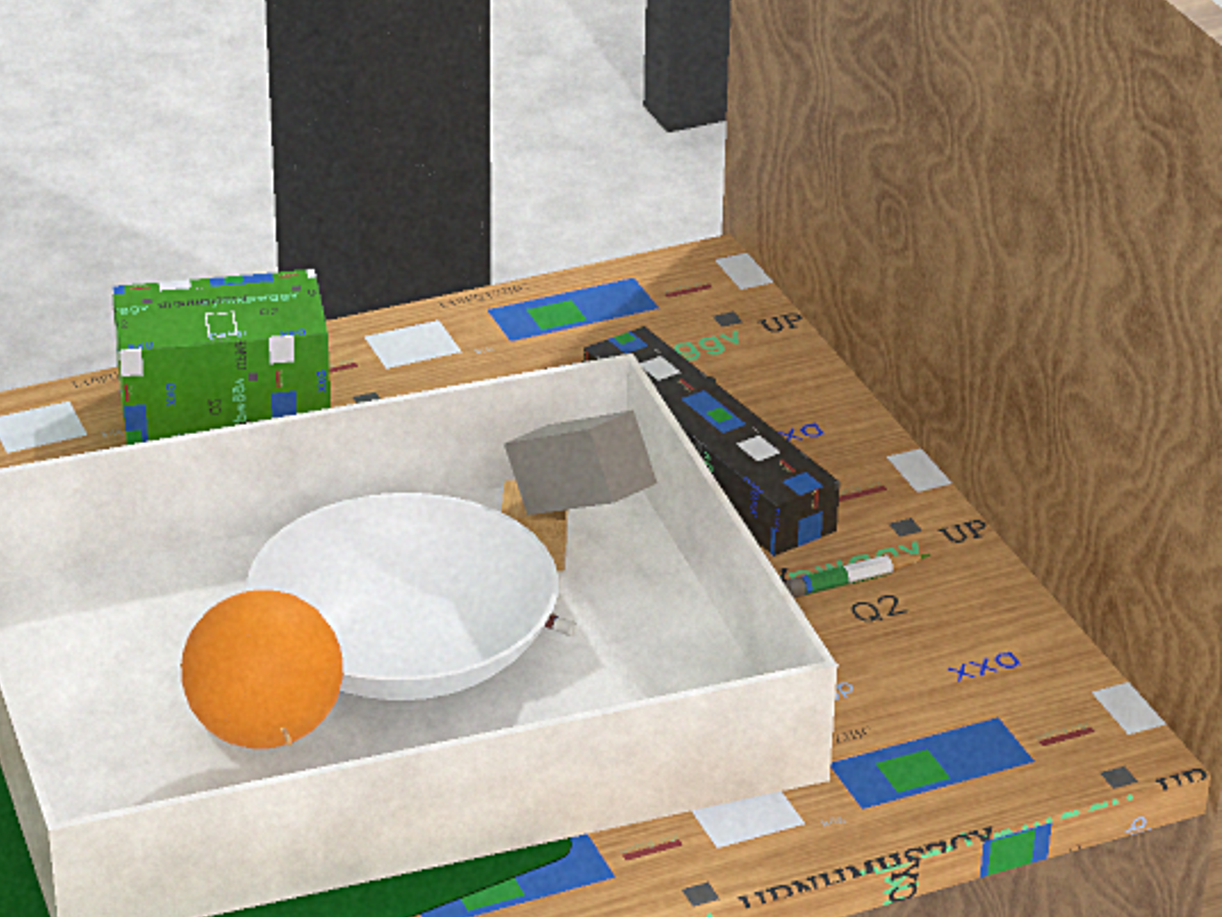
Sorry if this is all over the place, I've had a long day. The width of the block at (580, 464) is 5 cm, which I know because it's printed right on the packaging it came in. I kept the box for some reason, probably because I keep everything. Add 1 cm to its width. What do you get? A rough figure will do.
6 cm.
